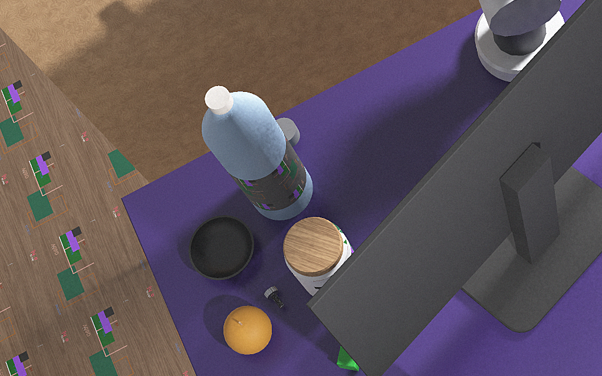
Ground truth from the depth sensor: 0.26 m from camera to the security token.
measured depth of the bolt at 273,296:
1.66 m
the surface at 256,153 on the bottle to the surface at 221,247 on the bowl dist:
0.25 m
